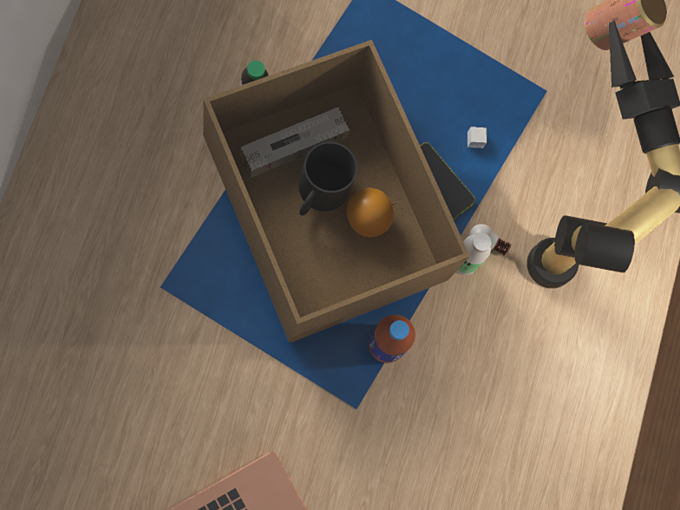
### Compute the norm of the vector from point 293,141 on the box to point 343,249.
About 21 centimeters.

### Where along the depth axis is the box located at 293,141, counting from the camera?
About 203 centimeters.

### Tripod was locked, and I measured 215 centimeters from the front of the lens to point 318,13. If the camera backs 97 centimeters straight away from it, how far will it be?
312 centimeters.

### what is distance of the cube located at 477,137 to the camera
About 209 centimeters.

